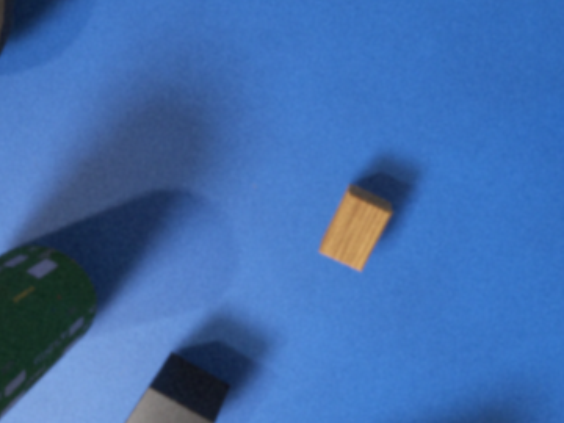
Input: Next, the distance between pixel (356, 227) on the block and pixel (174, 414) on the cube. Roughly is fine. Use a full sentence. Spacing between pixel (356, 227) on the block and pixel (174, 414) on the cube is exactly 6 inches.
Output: The straight-line distance between pixel (356, 227) on the block and pixel (174, 414) on the cube is 6 inches.
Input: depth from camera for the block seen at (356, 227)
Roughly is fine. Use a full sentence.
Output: The block seen at (356, 227) sits 14 inches from the camera.
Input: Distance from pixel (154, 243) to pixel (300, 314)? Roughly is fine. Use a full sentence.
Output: The 3D distance between pixel (300, 314) and pixel (154, 243) comes to 4 inches.
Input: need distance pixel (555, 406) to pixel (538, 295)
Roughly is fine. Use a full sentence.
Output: As the crow flies, pixel (555, 406) to pixel (538, 295) is 3 inches.
